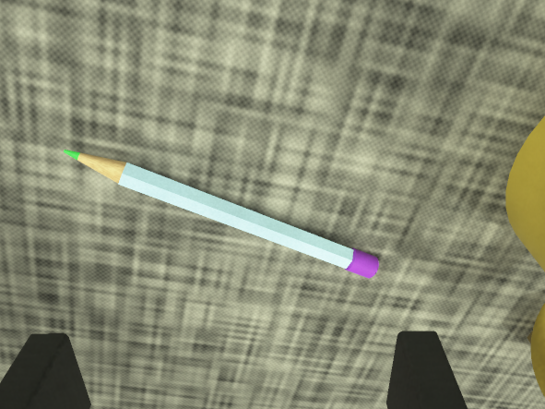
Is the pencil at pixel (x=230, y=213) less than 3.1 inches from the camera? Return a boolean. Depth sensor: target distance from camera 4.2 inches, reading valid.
false

